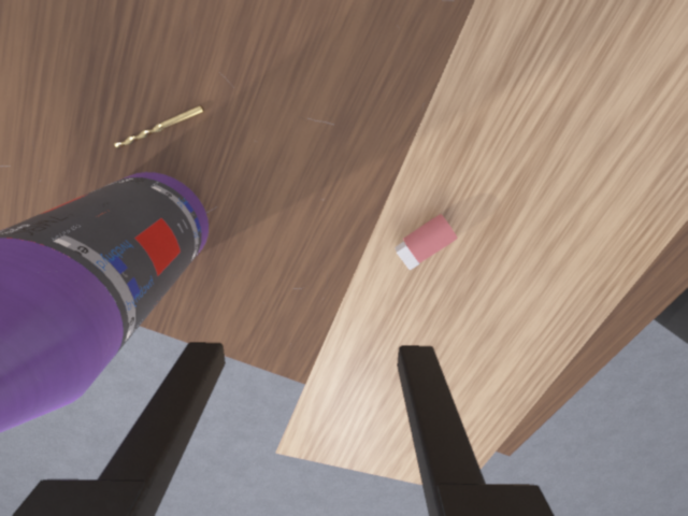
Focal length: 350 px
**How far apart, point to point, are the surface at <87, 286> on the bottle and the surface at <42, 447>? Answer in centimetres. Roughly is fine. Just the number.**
170

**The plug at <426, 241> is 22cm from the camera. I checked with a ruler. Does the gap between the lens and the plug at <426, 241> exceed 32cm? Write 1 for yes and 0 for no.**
0

